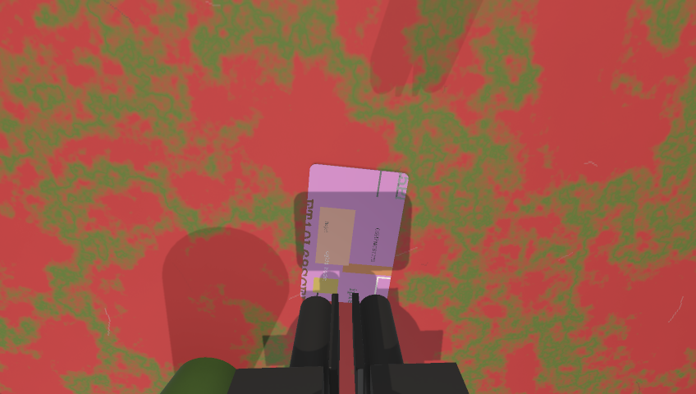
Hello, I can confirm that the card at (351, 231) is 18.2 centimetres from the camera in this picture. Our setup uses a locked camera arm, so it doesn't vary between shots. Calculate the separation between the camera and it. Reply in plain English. Based on your figure, 18.2 centimetres.
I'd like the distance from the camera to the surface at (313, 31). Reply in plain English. 14.9 centimetres from the camera.
